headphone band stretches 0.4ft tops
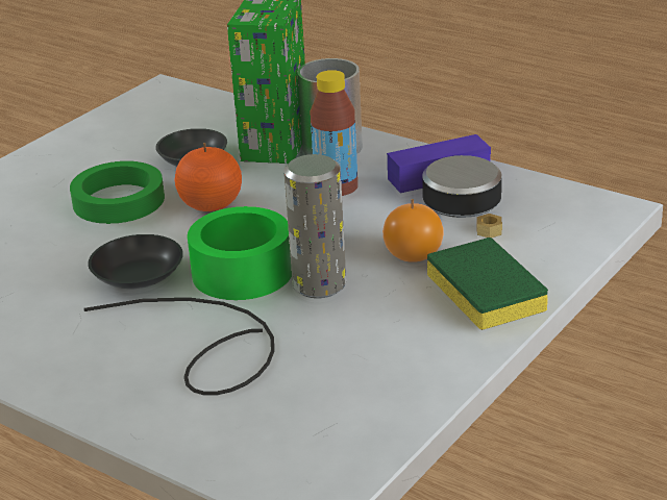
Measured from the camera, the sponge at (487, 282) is 4.2ft away.
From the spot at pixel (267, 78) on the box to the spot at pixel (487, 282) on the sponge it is 1.3ft.
